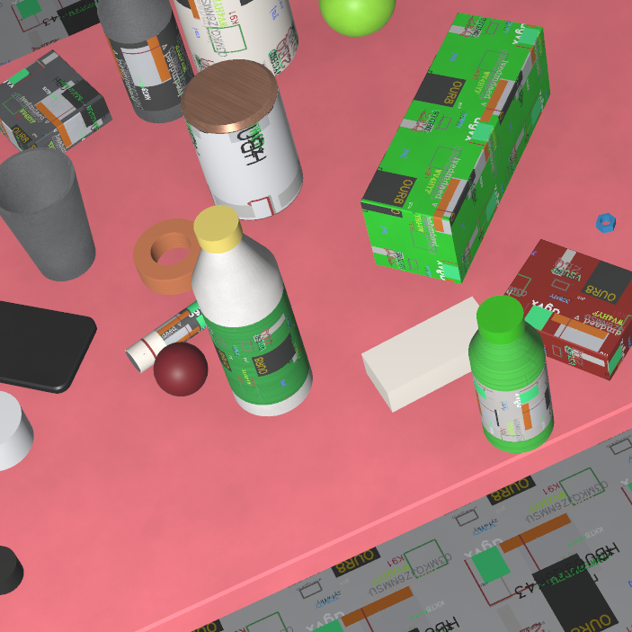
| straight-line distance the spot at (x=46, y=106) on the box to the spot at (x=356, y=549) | 0.48 m |
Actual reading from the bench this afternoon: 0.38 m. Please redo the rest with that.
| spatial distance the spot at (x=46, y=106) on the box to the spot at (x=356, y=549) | 0.38 m |
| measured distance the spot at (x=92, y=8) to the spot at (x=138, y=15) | 1.02 m |
